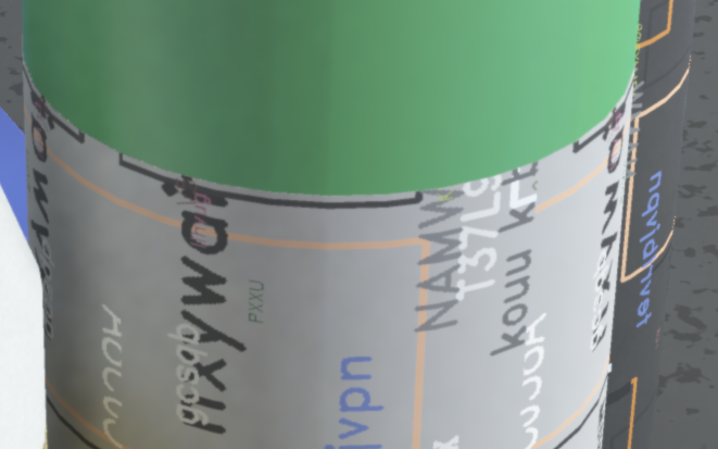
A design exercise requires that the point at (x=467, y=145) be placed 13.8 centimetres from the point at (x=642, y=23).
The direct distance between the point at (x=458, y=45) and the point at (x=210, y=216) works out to 4.2 centimetres.
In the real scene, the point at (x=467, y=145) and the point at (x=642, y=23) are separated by 14.9 centimetres, point to point.
